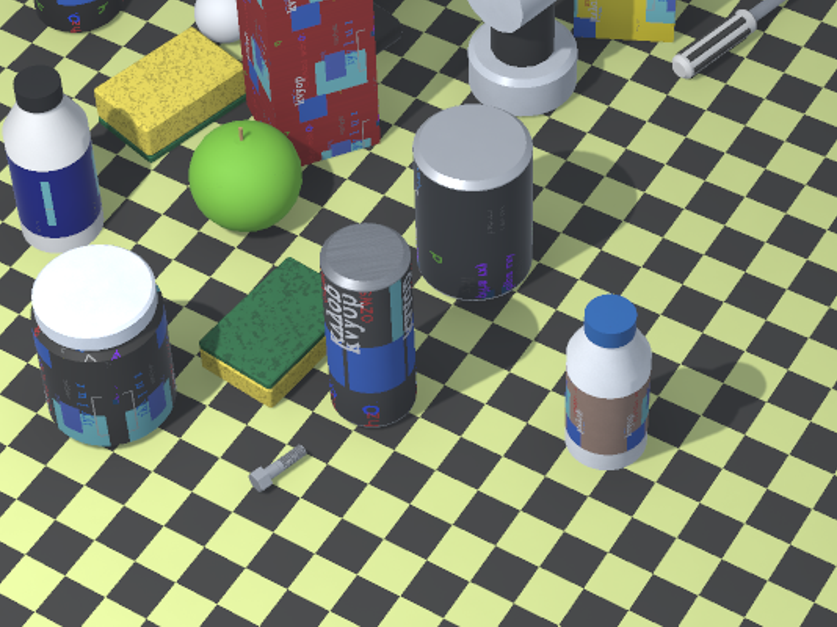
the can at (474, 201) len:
0.13 metres
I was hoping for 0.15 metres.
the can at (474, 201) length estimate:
0.13 metres
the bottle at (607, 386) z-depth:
1.52 metres
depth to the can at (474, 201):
1.6 metres
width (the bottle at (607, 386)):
0.05 metres
